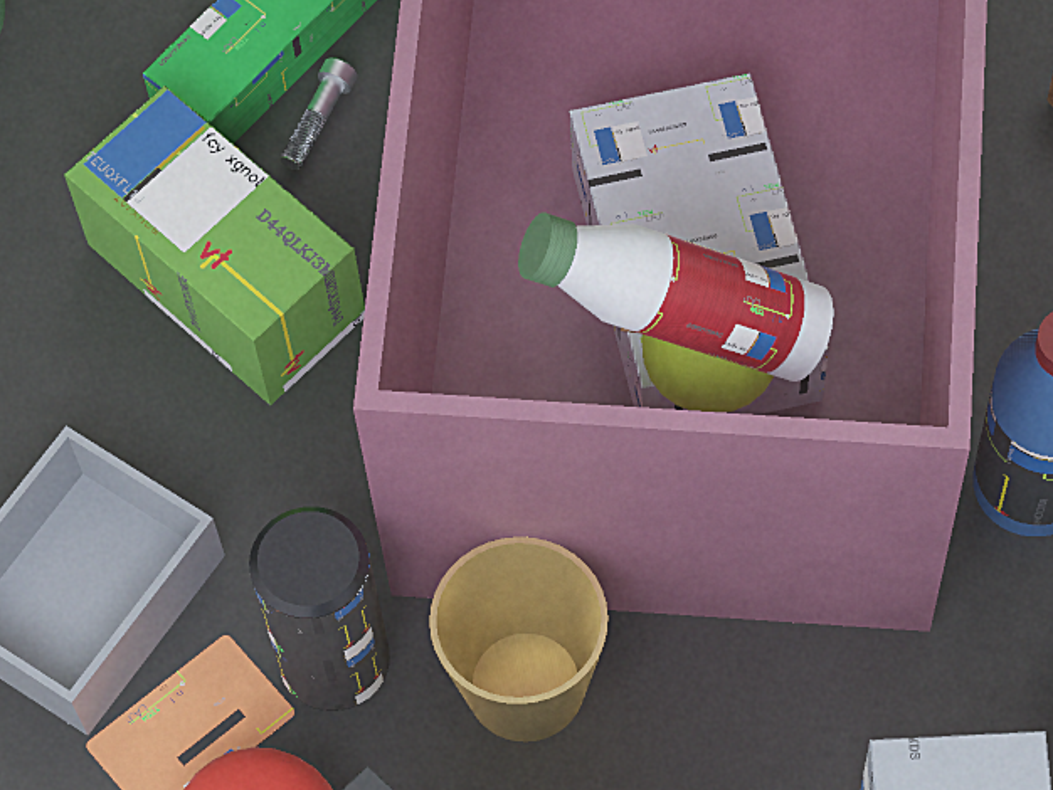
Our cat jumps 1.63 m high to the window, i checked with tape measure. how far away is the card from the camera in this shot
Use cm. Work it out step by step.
Real size ≈ 8.5 cm
Edge pixels: (119, 786), (261, 673)
Size in the image = sqrt((261 - 119)^2 + (786 - 673)^2) = 181 px
Focal length ≈ 3340 px
Depth = focal length * real size / size in the image = 3340 * 8.5 / 181 = 156.9 cm
